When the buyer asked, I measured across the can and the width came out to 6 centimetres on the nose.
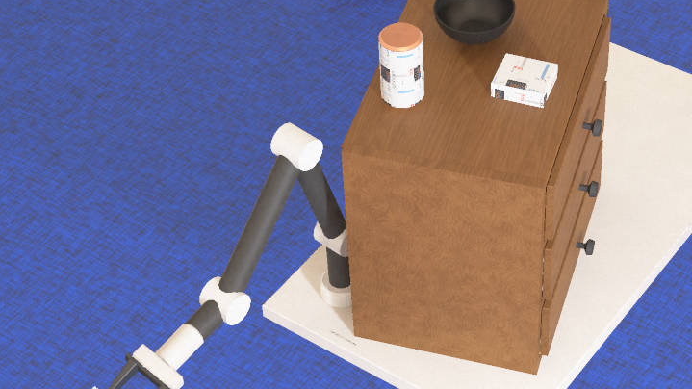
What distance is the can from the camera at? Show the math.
True size = 6.0 cm (from the question)
Edges: (380, 66), (423, 64)
Size in the image = sqrt((423 - 380)^2 + (66 - 64)^2) = 43 px
Focal length ≈ 1850 px
Distance = focal length * true size / size in the image = 1850 * 6.0 / 43 = 258.1 cm
